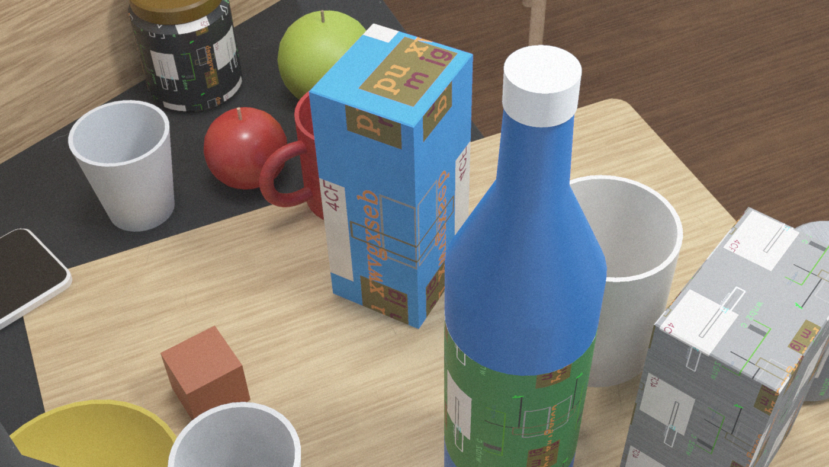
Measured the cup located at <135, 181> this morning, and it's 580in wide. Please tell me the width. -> I think there's been a mix-up: it looks like 2.5in, not 580in.
